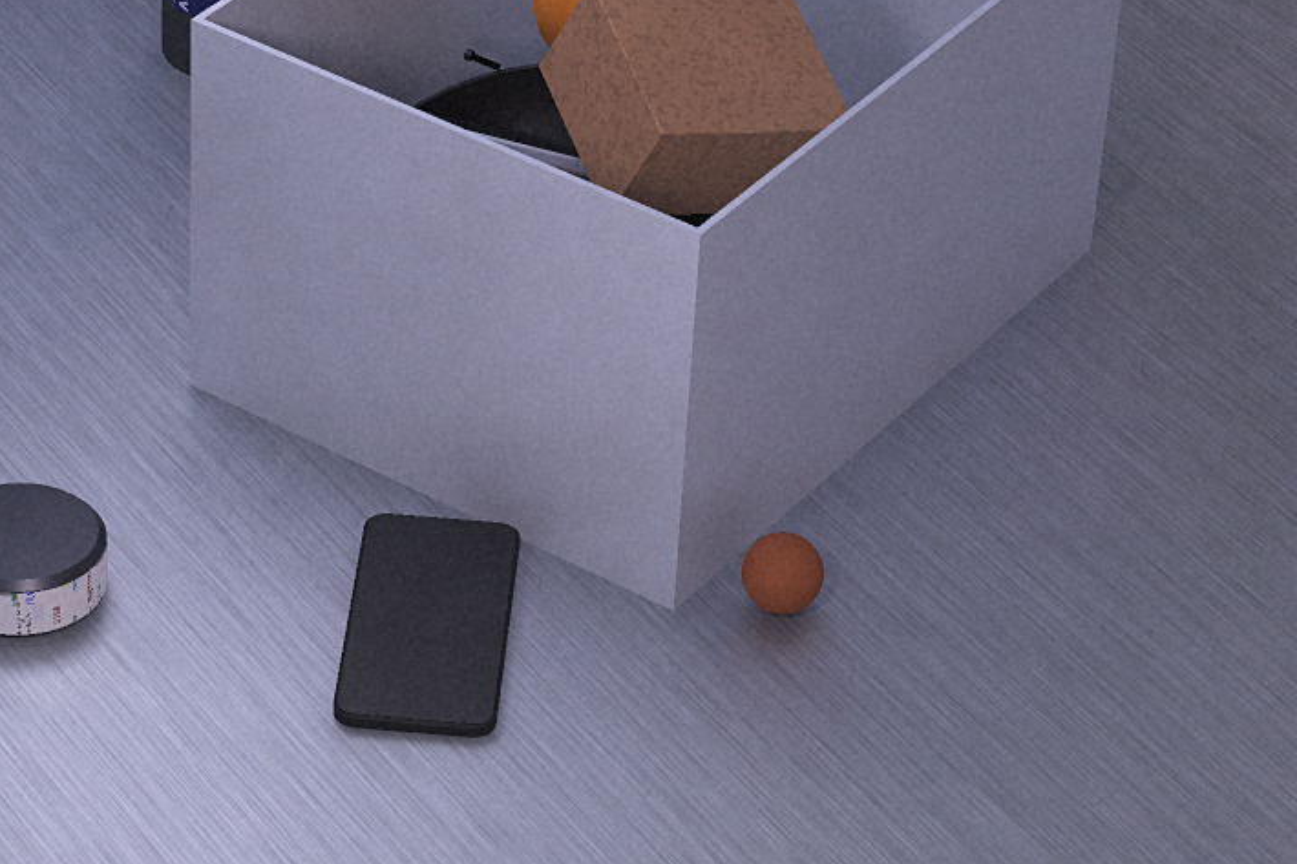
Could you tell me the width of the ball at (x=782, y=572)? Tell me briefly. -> The width across the ball at (x=782, y=572) works out to 4 cm.
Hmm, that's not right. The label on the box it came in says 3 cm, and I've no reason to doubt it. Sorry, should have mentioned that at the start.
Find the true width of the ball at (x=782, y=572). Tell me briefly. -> Edge to edge, the ball at (x=782, y=572) spans 3 cm.
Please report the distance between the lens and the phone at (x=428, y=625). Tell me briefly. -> In camera coordinates, the phone at (x=428, y=625) has a depth of 189 cm.
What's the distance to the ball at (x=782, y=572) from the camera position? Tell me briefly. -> The range from the camera to the ball at (x=782, y=572) is 189 cm.
